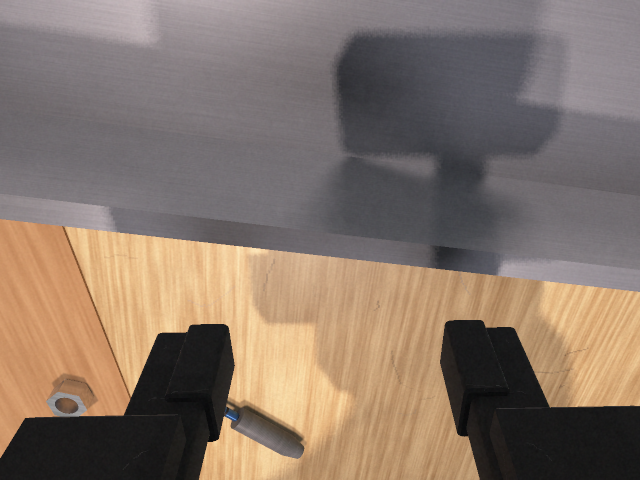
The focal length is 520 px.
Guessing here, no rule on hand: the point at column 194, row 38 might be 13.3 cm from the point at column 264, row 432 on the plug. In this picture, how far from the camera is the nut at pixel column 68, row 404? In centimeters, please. 20.5
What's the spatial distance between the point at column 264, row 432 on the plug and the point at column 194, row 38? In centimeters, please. 14.7
